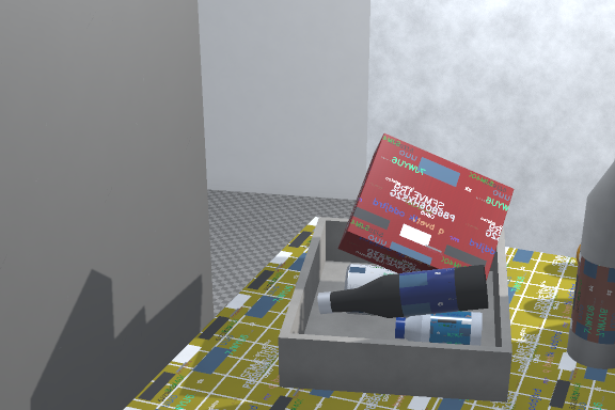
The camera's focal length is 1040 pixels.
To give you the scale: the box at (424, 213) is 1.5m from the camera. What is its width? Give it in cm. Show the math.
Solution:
Depth ~ 150.0 cm (as stated)
Endpoints: (360, 190), (496, 245)
Size in the image = sqrt((496 - 360)**2 + (245 - 190)**2) = 147 px
Actual size = depth * size in the image / focal length = 150.0 * 147 / 1040 = 21.2 cm
